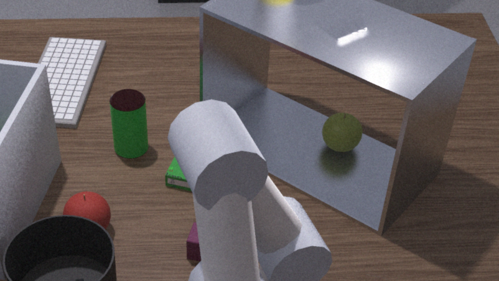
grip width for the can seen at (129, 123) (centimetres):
6
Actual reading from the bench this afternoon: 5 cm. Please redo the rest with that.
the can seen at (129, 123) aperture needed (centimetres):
5
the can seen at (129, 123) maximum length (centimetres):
10
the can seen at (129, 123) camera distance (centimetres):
113
